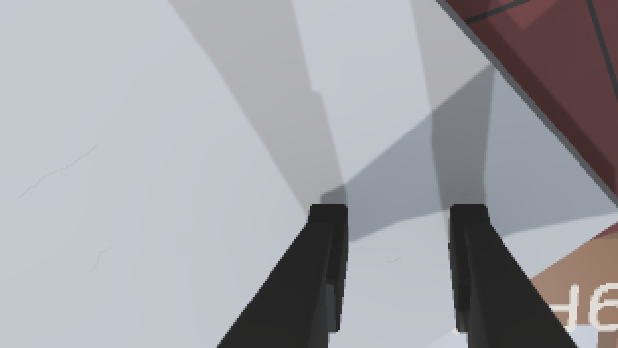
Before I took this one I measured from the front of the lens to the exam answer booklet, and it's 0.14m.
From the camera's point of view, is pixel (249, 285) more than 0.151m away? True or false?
False

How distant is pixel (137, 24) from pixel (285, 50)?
0.021m

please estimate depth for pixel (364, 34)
0.103m

